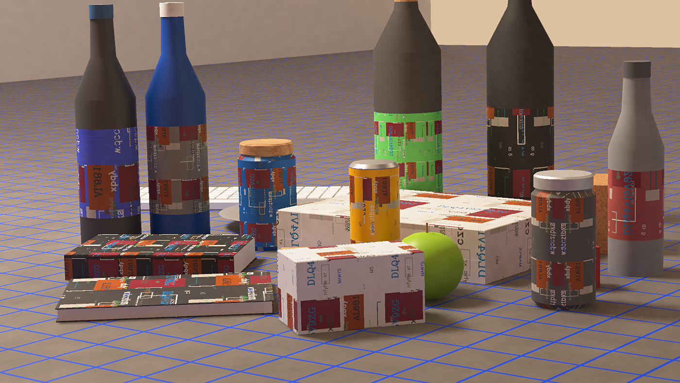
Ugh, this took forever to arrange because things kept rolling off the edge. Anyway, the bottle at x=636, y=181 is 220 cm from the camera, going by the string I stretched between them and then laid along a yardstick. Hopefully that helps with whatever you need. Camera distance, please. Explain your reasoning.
Distance = 220.0 cm (as stated)
So the depth is 220.0 cm.
